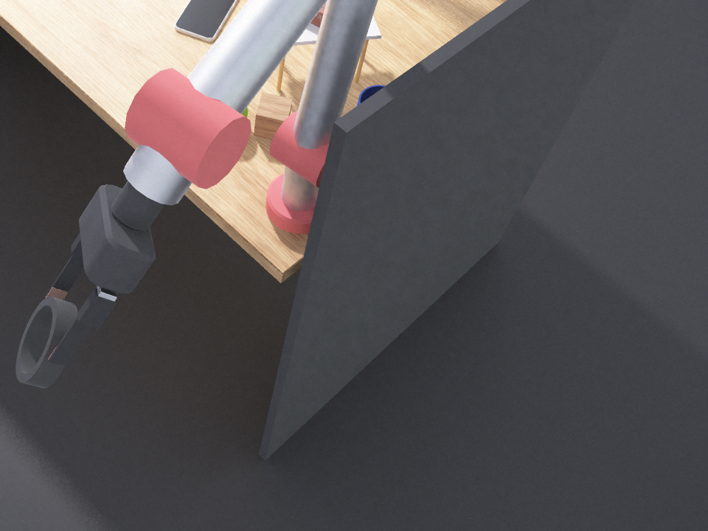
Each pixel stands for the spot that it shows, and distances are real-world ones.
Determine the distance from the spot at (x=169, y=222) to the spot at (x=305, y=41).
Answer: 91.6 centimeters
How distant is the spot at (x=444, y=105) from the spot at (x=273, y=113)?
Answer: 35.9 centimeters
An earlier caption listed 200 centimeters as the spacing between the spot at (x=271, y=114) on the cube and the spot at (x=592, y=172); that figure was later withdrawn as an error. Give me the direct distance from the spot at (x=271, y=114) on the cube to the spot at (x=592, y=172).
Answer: 141.5 centimeters
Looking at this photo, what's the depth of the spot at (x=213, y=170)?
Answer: 81.1 centimeters
